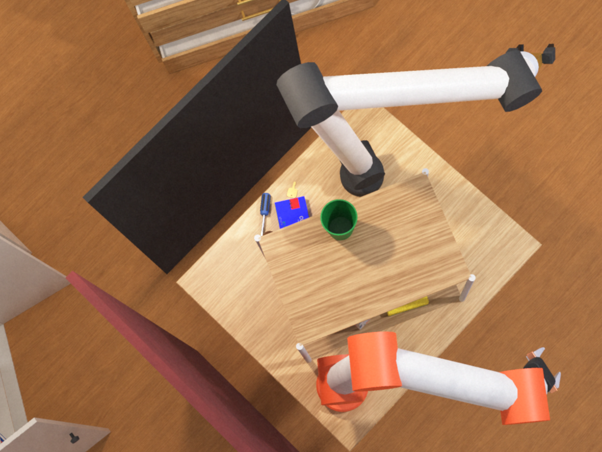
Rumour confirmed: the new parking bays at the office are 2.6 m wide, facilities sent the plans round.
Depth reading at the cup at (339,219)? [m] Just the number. 2.33
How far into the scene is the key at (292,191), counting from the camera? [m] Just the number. 2.66
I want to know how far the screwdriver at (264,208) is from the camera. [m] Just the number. 2.64
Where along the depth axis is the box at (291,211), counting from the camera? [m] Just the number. 2.62
